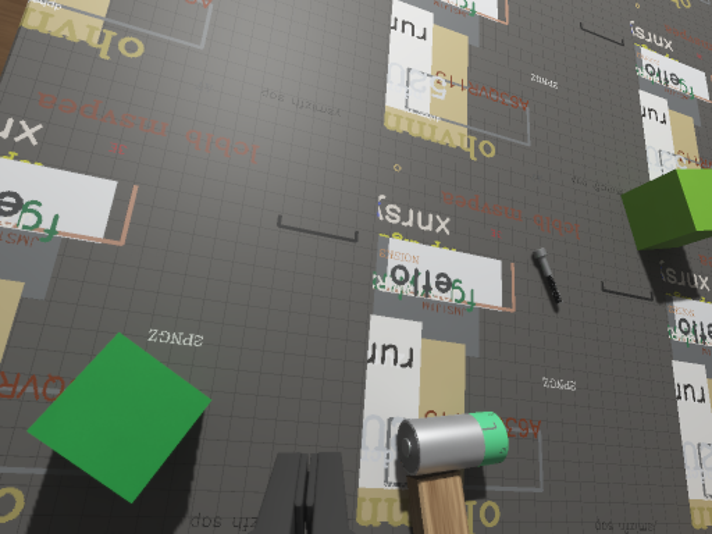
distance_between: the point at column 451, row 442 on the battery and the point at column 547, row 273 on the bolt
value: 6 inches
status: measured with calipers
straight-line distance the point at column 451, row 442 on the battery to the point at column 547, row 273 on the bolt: 6 inches
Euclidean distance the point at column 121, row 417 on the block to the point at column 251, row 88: 9 inches
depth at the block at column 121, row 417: 7 inches
